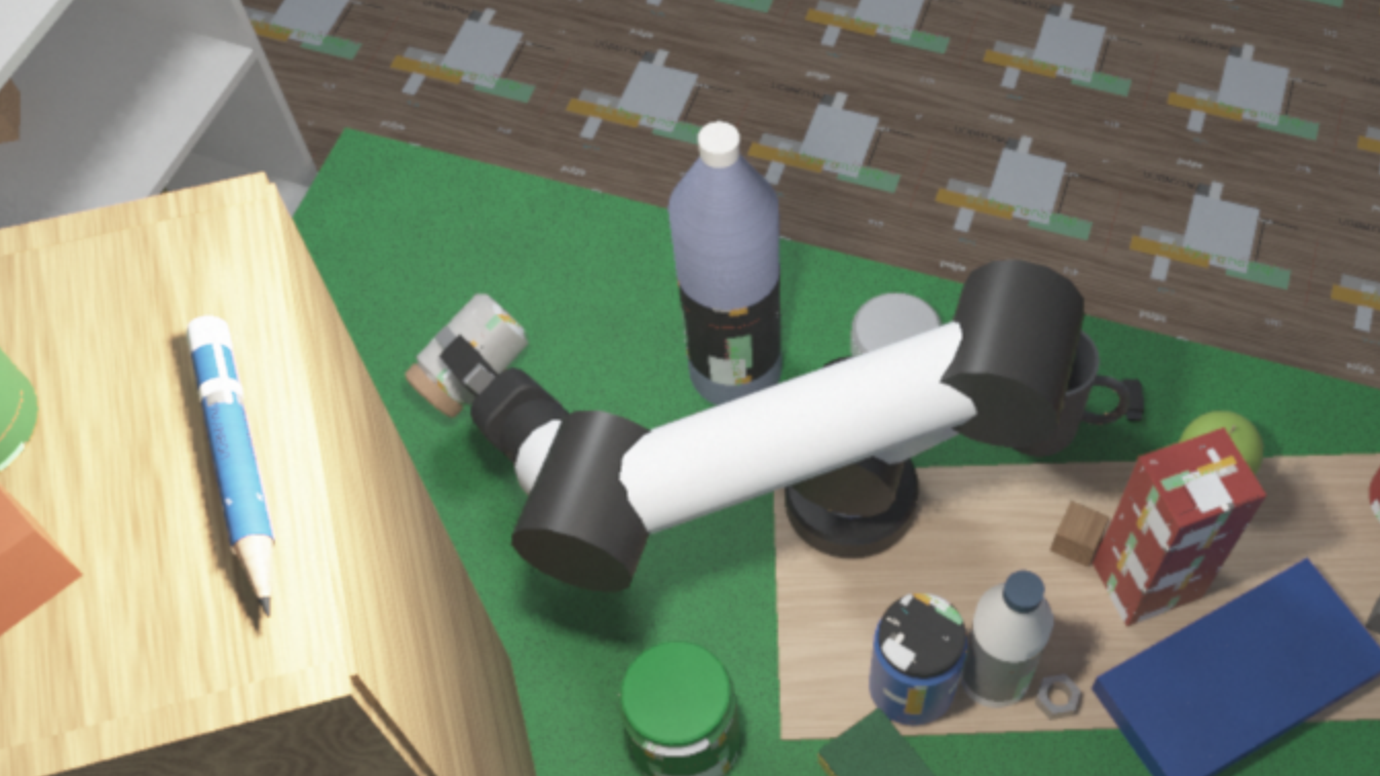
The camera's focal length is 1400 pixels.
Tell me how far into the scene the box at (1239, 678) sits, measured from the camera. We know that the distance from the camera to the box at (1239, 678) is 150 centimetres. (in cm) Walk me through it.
Distance ≈ 150.0 cm (given)
No estimate is needed, so the answer is 150.0 cm.
